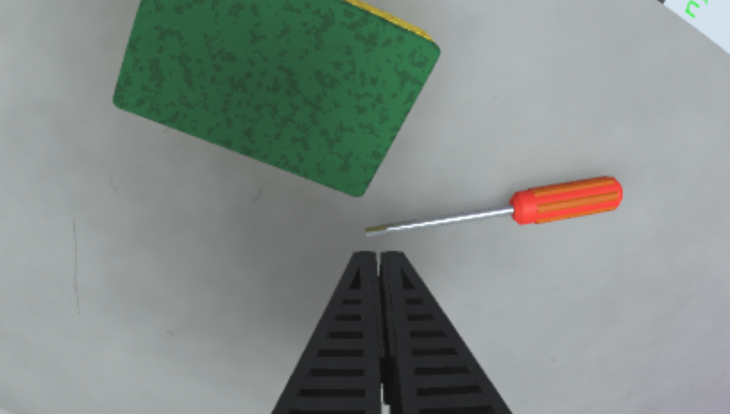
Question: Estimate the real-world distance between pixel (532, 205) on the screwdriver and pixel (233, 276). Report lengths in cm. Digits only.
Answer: 15.3

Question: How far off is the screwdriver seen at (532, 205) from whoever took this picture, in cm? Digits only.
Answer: 23.5

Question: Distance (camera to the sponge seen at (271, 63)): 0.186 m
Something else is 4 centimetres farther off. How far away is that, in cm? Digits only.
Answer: 22.6

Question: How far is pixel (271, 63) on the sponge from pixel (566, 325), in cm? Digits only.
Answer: 24.4

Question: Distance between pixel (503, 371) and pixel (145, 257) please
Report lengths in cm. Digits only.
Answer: 23.7

